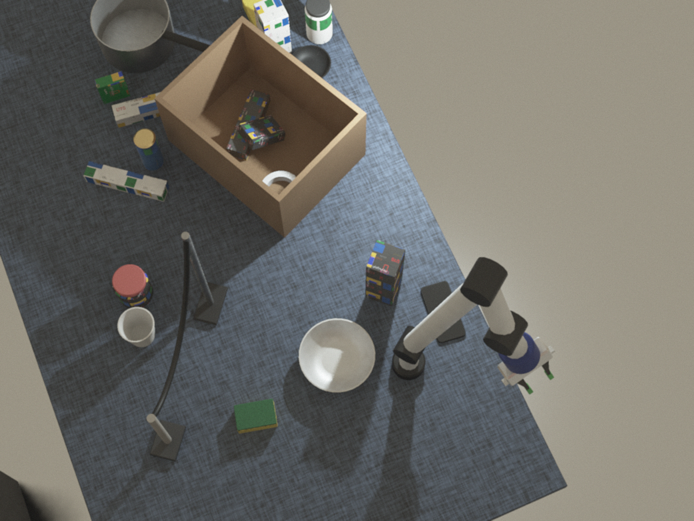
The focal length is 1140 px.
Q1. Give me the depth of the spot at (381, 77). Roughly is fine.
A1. Roughly 4 m.

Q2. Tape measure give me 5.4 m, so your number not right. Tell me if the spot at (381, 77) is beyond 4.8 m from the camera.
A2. yes

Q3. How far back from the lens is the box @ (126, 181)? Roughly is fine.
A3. It's 3.8 m away.

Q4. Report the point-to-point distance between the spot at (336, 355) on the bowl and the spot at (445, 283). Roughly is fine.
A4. 0.4 m

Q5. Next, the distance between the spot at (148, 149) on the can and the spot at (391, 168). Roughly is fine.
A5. I get 0.8 m.

